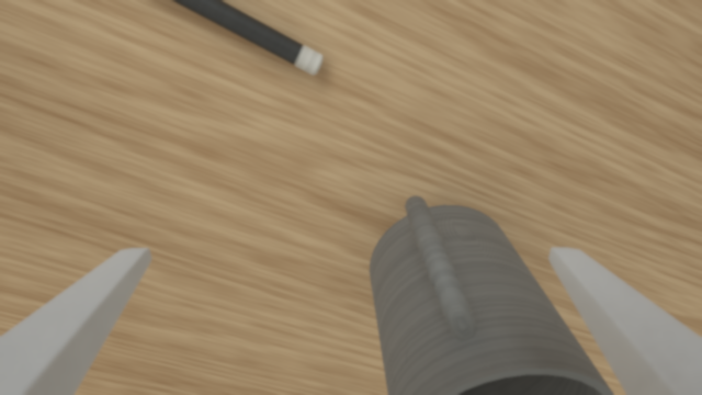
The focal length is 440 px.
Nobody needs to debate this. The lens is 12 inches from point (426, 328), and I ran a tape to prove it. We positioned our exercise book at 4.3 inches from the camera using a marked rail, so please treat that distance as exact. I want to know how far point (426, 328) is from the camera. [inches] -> 12 inches
